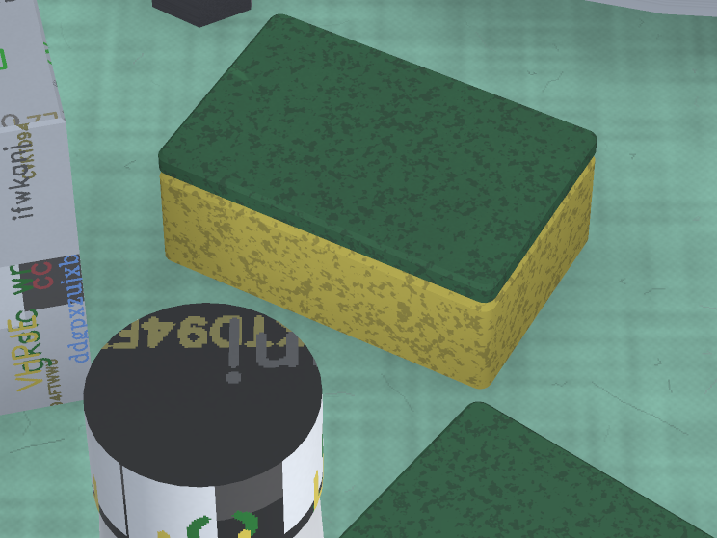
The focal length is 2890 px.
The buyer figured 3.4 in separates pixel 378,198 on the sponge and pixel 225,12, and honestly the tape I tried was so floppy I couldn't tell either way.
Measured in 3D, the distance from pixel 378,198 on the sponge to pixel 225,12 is 4.4 in.
